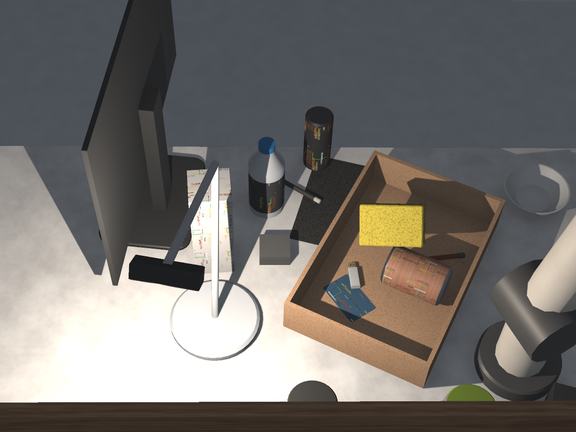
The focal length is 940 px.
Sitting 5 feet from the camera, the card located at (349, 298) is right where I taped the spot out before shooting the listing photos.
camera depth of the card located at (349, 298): 5 feet.
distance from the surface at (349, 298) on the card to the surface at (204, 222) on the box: 1 foot.
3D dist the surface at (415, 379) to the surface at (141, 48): 2 feet.
